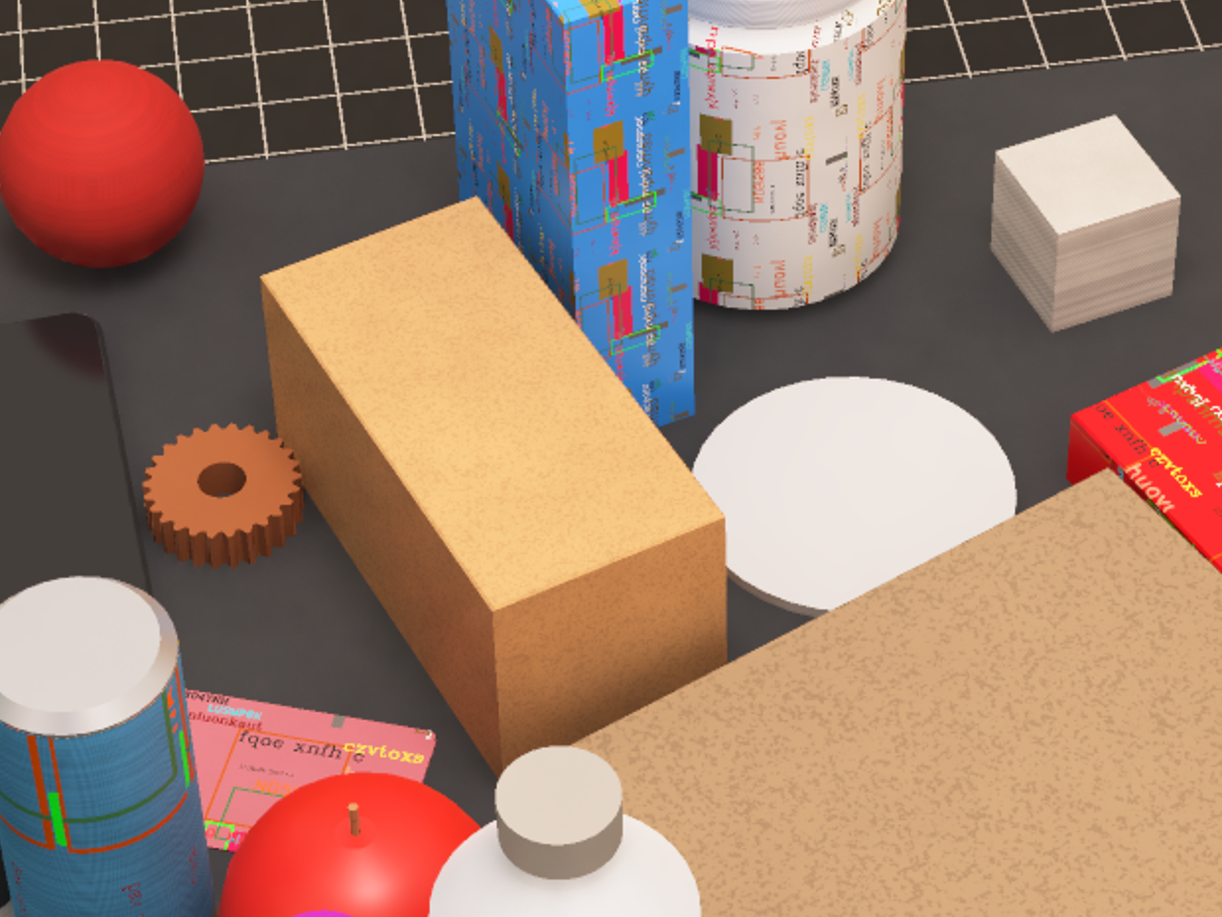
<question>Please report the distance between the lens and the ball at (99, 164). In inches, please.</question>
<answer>Approximately 49.9 inches.</answer>
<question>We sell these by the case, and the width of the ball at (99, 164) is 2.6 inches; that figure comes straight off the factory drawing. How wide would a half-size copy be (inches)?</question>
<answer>That comes to 1.3 inches.</answer>
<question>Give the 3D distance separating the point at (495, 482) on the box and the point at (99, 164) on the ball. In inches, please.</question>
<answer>Straight line: 8.3 inches.</answer>
